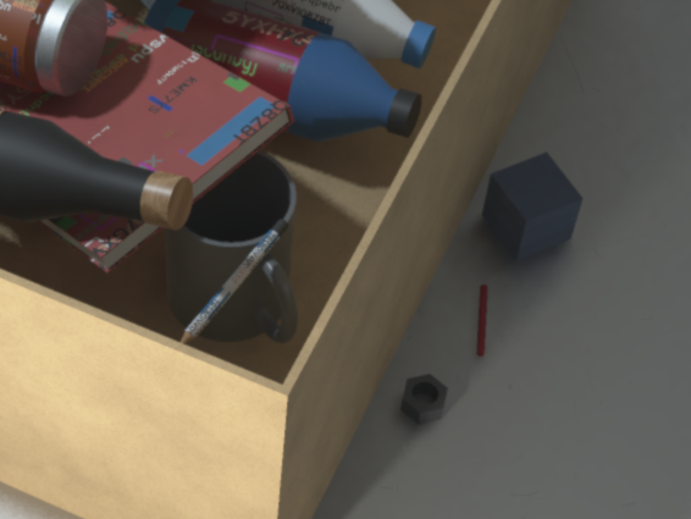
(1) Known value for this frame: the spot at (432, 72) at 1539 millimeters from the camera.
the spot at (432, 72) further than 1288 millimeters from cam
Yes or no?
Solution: yes
